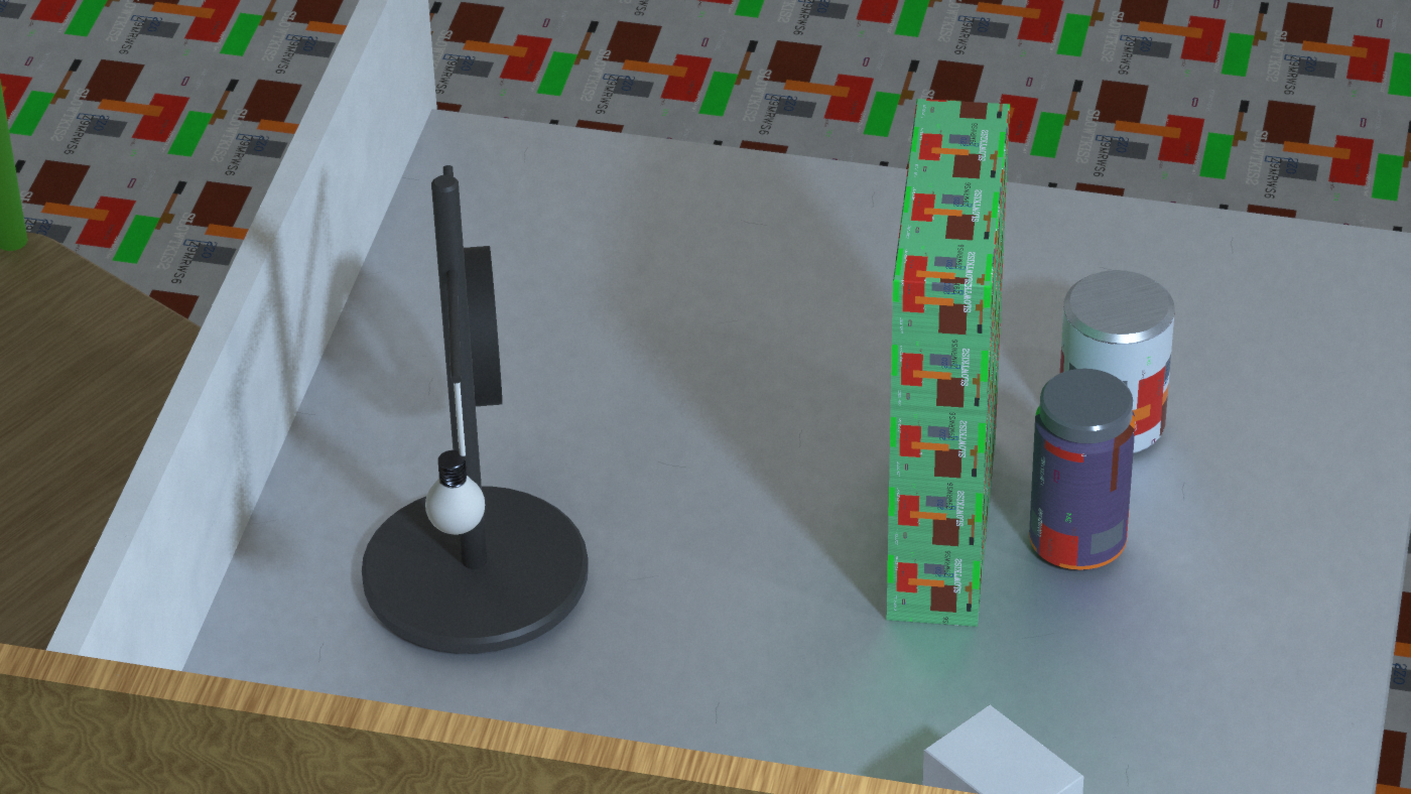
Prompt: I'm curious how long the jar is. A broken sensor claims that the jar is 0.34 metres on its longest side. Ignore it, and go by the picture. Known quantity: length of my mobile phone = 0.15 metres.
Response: 0.14 metres

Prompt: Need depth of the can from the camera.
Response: 2.63 metres

